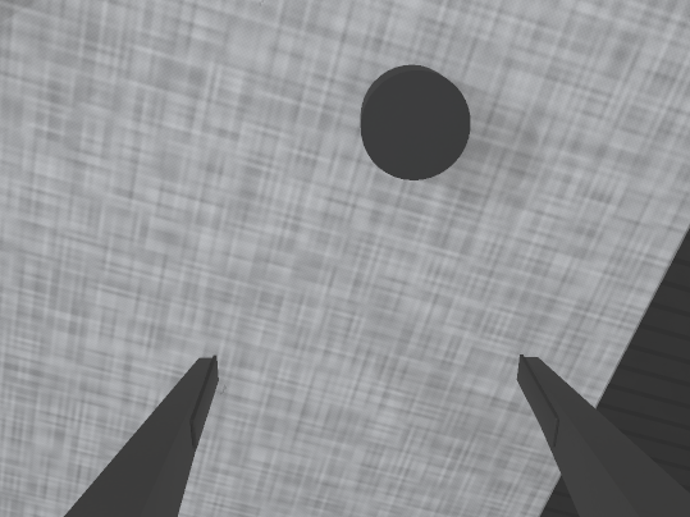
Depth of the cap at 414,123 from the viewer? 16.6 centimetres.
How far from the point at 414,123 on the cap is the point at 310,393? 11.1 centimetres.
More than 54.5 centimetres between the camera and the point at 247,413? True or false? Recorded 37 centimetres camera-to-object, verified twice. False.
